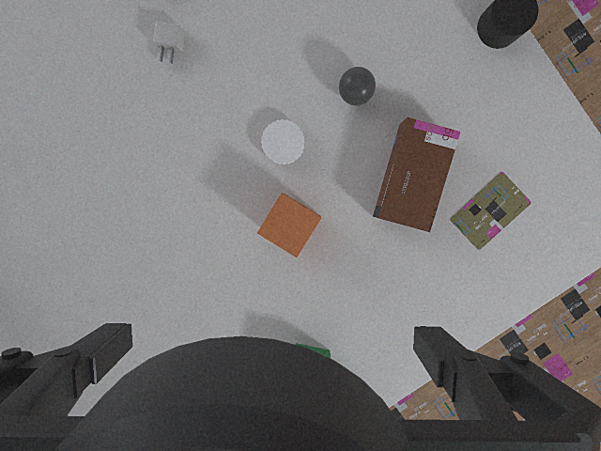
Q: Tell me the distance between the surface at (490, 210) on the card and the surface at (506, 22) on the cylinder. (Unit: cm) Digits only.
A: 21.1
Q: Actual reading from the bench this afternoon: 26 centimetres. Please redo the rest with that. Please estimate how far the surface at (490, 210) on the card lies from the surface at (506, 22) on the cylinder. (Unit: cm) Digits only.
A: 26
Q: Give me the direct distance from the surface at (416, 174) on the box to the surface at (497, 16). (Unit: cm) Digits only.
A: 23.6
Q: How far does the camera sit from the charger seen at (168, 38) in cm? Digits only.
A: 53
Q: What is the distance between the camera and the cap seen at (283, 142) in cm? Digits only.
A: 54
